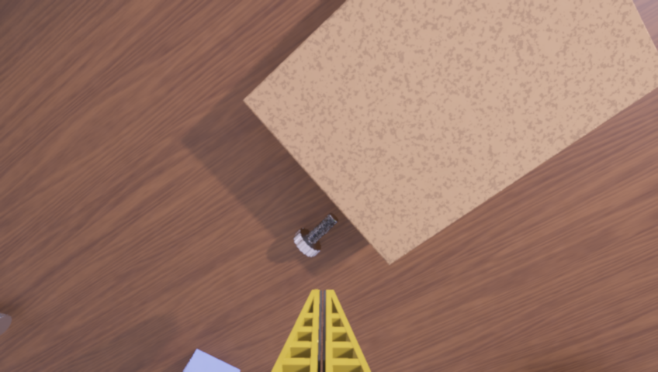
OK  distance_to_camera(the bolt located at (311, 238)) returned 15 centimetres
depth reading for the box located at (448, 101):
11 centimetres
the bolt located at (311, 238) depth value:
15 centimetres
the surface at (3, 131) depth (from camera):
15.1 centimetres
